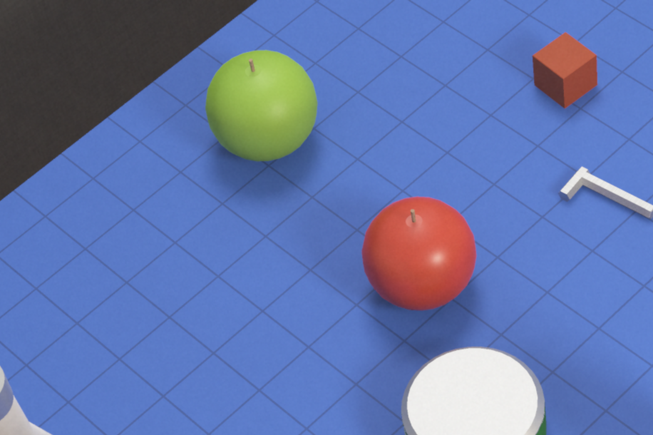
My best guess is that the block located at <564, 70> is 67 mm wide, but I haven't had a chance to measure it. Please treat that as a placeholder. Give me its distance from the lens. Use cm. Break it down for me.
Real size ≈ 4.4 cm
Edges: (539, 88), (590, 51)
Apparent size = √((590 − 539)² + (88 − 51)²) = 63 px
Focal length ≈ 1950 px
Depth = focal length × real size / apparent size = 1950 × 4.4 / 63 = 136.2 cm
